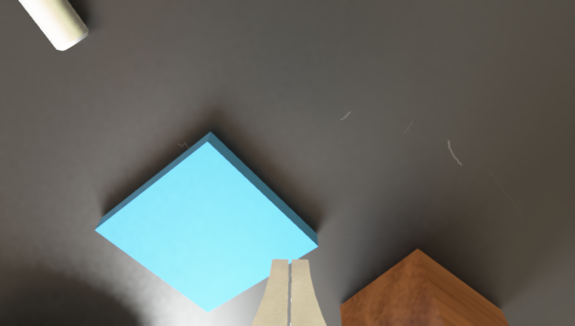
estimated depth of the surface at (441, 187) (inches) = 7.8
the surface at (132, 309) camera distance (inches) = 9.5
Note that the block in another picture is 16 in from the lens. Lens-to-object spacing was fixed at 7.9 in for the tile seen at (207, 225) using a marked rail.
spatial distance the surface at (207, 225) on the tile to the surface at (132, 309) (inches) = 3.2
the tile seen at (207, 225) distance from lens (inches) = 7.9
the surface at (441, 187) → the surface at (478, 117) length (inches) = 1.4
